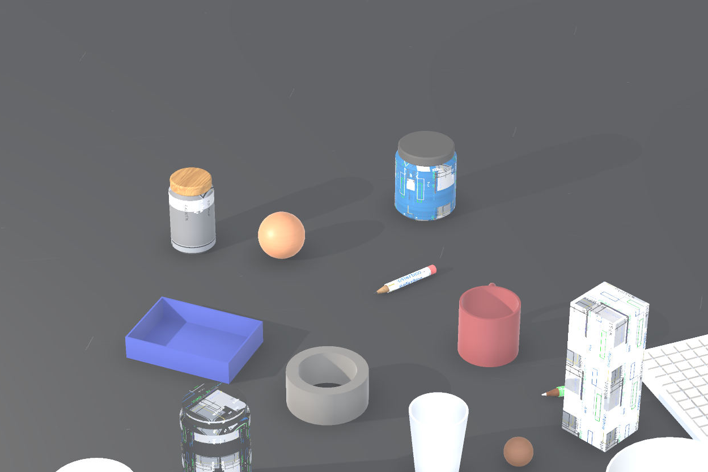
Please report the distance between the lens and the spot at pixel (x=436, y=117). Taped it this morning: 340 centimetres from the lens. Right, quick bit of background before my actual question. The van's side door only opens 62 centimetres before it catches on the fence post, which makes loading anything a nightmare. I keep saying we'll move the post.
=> 340 centimetres
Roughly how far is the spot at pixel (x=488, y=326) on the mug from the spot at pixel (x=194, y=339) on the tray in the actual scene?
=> approximately 40 centimetres
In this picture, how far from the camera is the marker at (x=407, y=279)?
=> approximately 298 centimetres
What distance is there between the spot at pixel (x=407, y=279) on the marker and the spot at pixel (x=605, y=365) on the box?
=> approximately 46 centimetres
